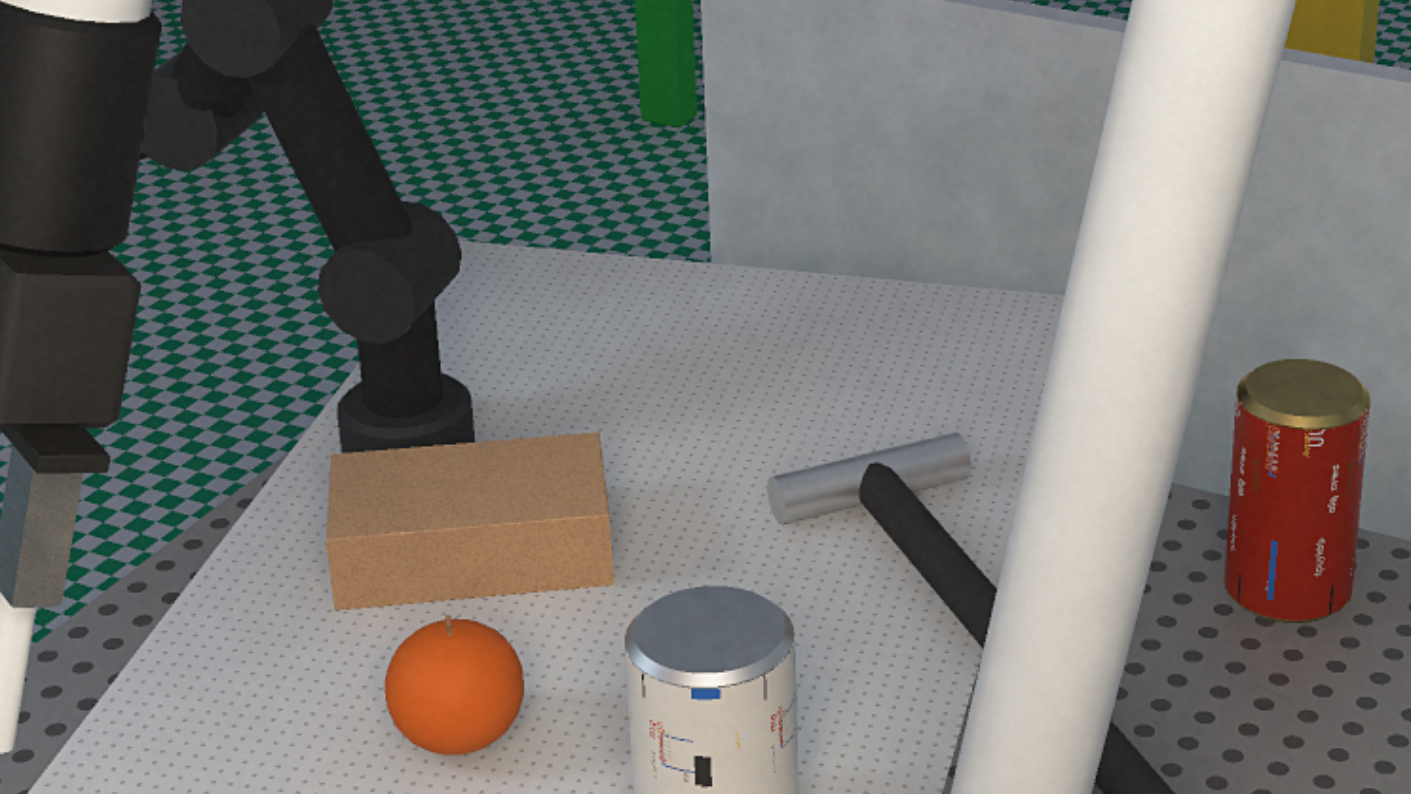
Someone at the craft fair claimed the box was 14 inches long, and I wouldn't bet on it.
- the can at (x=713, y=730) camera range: 44.8 inches
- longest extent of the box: 5.6 inches
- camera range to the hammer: 52.6 inches
